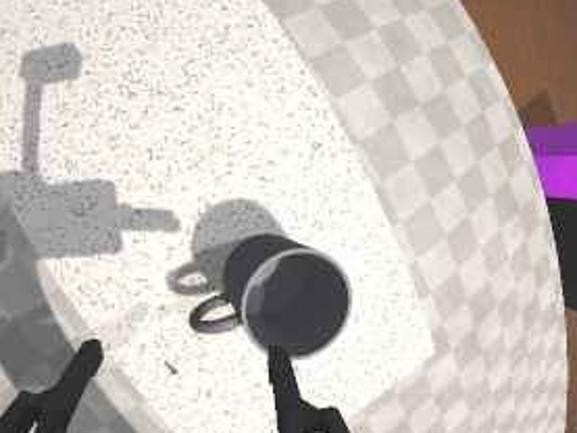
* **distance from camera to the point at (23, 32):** 248 mm
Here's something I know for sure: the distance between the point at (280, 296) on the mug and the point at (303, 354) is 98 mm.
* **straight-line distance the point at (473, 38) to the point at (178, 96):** 399 mm
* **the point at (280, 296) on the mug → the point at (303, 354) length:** 98 mm
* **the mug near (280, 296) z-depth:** 349 mm
